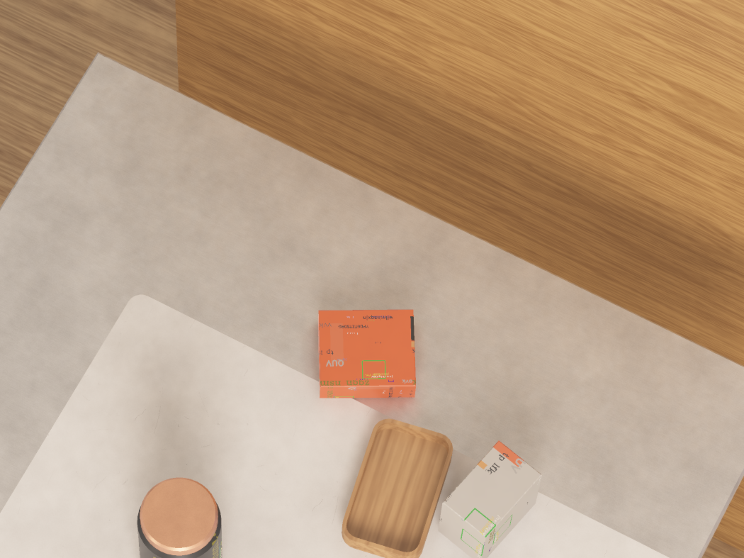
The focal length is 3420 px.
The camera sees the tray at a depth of 3.03 m.
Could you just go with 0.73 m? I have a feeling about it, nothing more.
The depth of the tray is 3.03 m.
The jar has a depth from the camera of 2.87 m.
